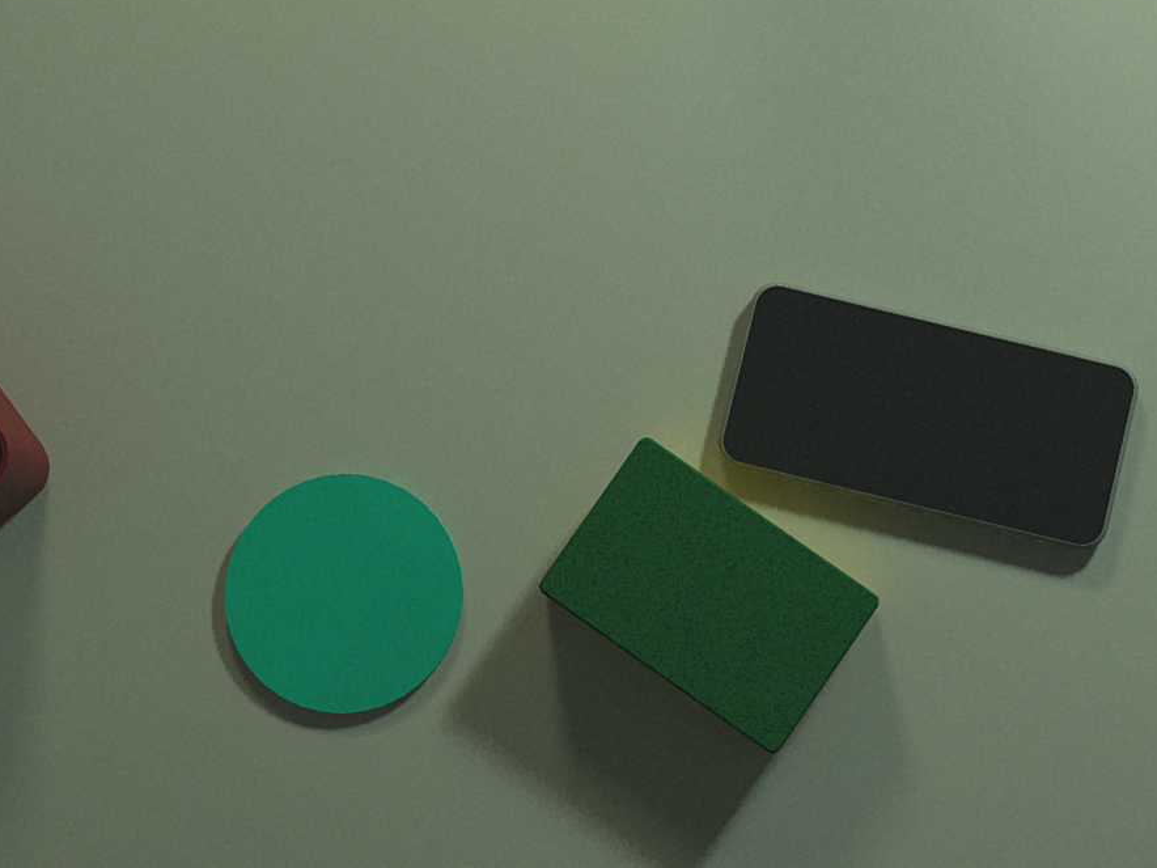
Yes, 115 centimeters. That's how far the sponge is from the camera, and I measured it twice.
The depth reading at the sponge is 115 centimeters.
